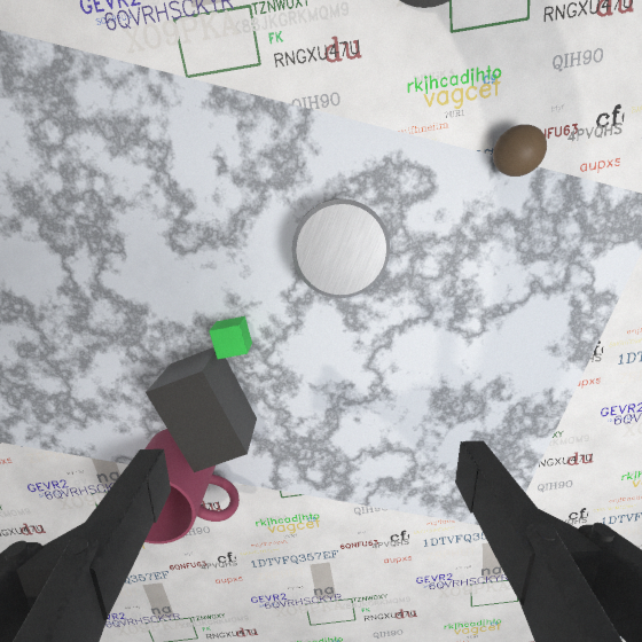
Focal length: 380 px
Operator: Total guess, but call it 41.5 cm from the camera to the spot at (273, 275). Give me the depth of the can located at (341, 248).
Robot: 32.3 cm.
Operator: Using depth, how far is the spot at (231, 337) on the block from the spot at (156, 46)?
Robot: 24.7 cm.
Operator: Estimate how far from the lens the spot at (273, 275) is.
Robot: 36.5 cm.
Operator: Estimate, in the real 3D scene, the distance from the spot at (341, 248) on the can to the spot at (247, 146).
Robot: 12.2 cm.
